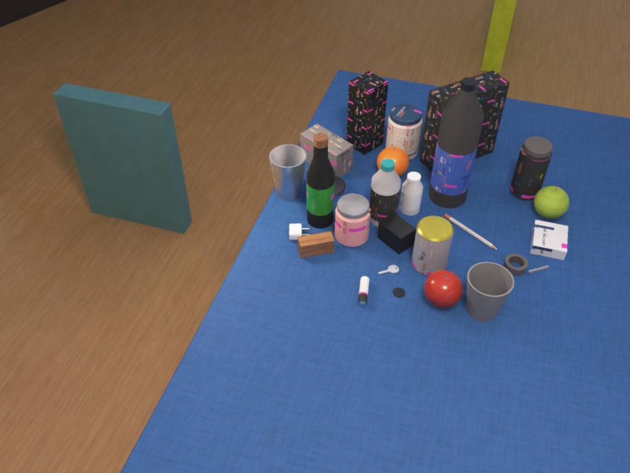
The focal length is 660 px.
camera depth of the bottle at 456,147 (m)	1.41
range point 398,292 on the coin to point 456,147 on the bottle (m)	0.34
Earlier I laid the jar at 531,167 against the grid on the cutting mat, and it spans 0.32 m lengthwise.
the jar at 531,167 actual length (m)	0.32
